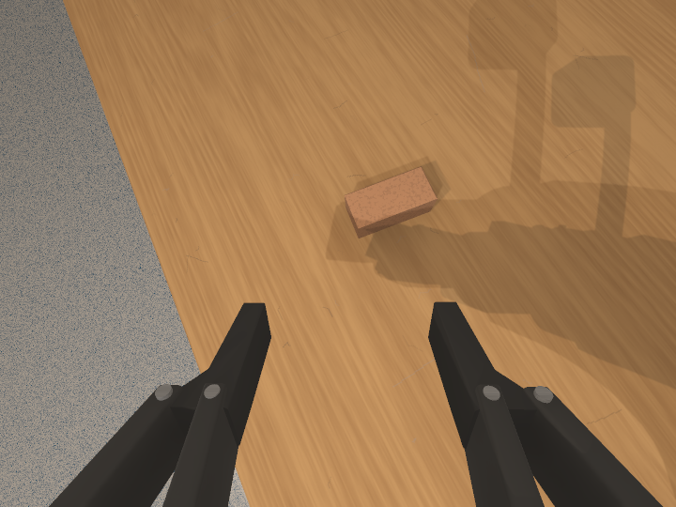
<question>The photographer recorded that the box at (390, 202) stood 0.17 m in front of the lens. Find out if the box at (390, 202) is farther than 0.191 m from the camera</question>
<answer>no</answer>
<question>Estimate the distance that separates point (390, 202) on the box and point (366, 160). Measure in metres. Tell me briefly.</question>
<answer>Straight line: 0.046 m.</answer>
